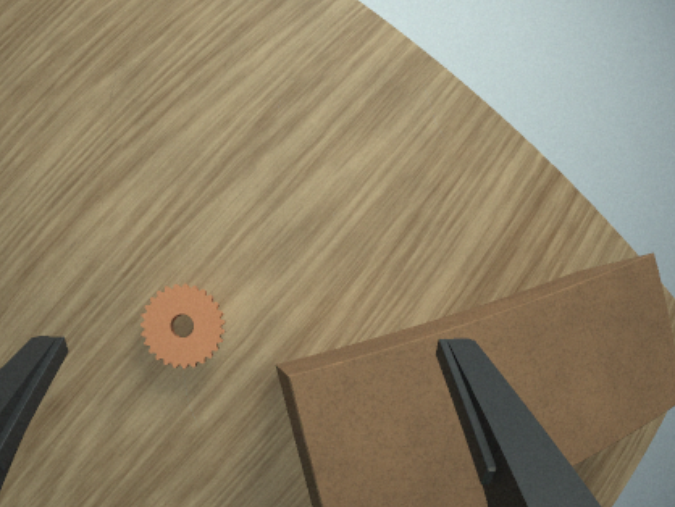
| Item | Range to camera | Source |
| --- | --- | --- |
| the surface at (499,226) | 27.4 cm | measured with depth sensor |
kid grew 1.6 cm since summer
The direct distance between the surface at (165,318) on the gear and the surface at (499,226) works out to 18.3 cm.
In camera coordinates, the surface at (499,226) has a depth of 27.4 cm.
